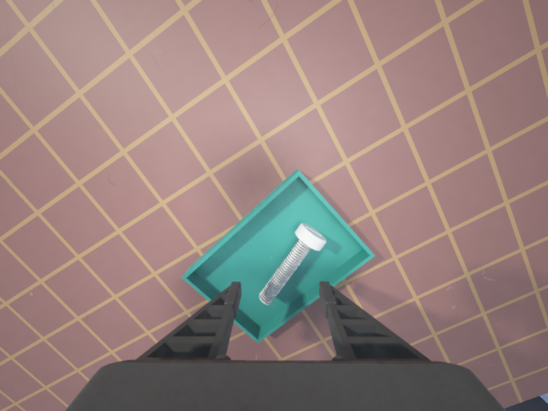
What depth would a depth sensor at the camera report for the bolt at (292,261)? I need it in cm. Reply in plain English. 12.9 cm from the camera.
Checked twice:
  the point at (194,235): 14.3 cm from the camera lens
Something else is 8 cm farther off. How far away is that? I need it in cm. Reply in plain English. That comes to 22.3 cm.
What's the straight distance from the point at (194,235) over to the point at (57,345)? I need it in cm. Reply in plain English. It comes to 15.5 cm.
